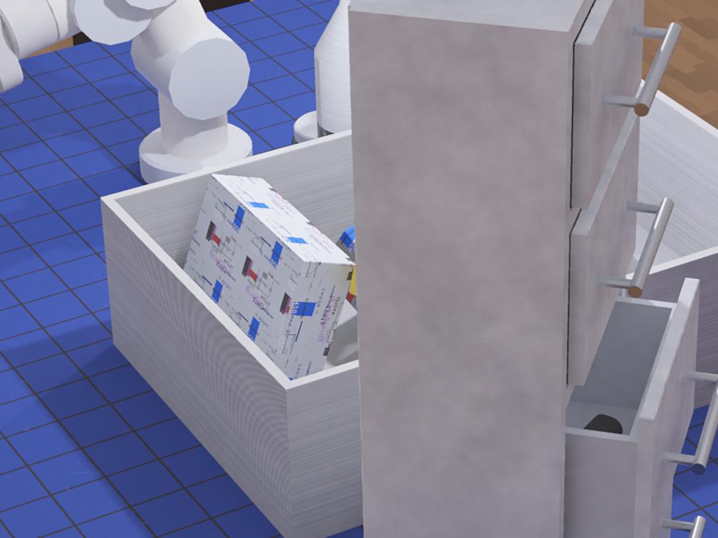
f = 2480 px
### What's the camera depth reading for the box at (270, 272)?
2.35 metres

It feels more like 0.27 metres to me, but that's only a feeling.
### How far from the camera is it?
2.35 metres

